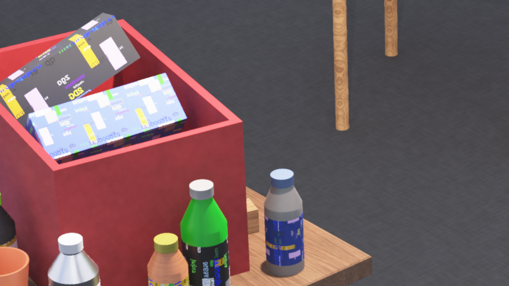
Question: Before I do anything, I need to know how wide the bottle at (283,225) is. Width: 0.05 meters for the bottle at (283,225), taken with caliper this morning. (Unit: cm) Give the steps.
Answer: Actual size ≈ 5.0 cm (from the question)
Answer: 5.0 cm
